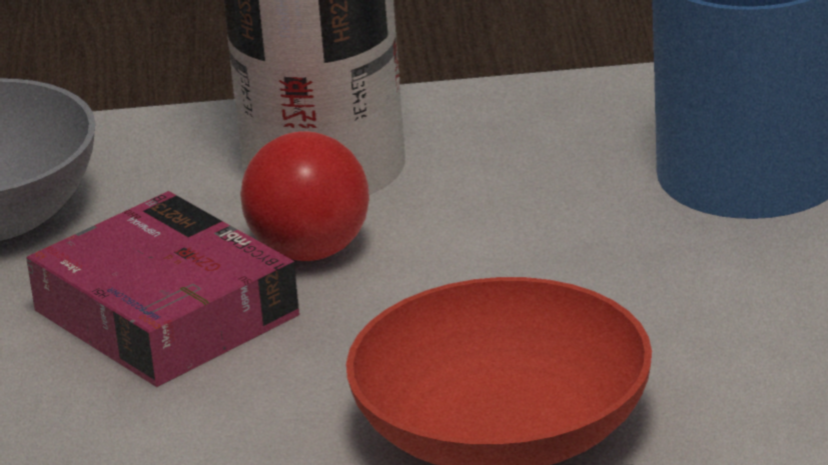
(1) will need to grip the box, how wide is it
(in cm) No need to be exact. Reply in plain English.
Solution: Approximately 9 cm.
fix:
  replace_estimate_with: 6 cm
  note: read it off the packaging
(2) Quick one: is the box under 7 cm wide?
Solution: yes
